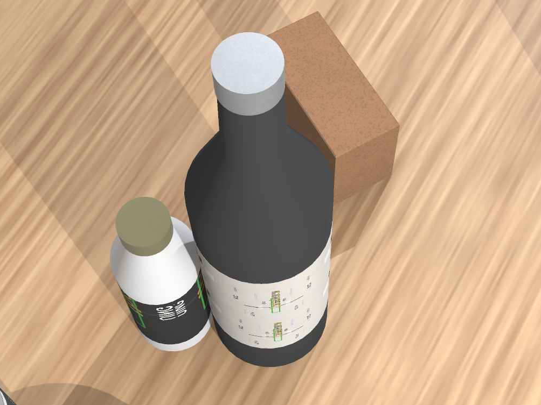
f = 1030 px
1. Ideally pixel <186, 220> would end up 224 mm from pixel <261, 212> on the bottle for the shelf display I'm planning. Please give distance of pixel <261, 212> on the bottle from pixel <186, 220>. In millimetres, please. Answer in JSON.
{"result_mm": 241}
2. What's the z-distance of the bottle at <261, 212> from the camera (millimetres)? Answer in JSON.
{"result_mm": 488}
